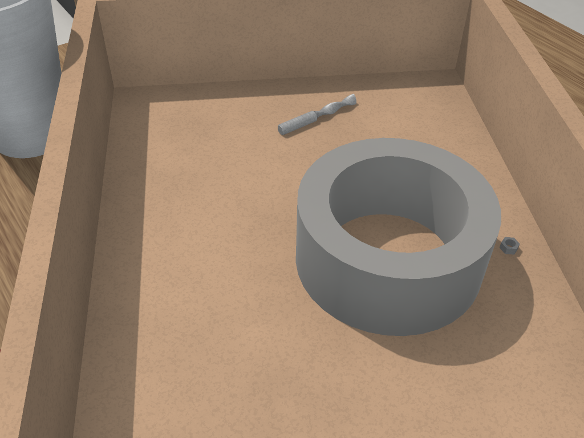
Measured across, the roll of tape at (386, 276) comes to 10 centimetres.
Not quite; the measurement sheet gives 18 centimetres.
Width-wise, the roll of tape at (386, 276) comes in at 18 centimetres.
